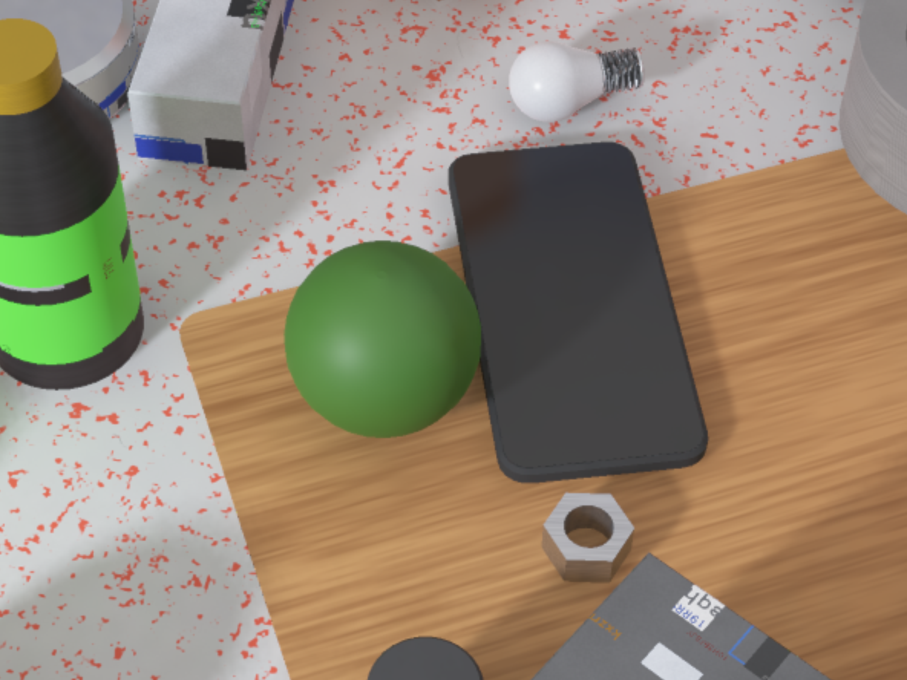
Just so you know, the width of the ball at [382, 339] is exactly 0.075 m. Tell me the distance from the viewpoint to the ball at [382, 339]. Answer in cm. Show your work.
Real size = 7.5 cm (as stated)
Edges: (284, 339), (480, 339)
Apparent size = 480 - 284 = 196 px
Focal length ~ 2000 px
Distance = focal length * real size / apparent size = 2000 * 7.5 / 196 = 76.5 cm
